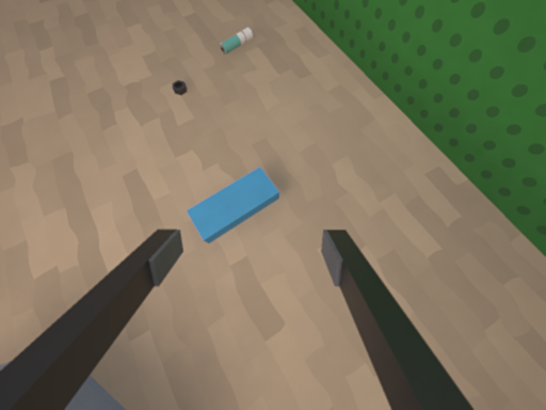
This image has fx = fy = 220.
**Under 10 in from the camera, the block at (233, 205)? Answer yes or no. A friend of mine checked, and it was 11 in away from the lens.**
No.

